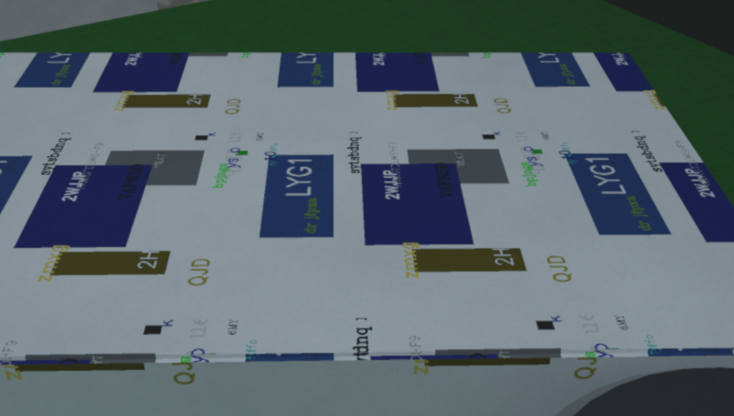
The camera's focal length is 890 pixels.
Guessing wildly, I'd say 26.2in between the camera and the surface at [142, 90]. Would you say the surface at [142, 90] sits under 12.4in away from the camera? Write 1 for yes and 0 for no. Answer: 1
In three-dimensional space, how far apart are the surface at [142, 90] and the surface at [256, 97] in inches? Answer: Approx. 1.3in
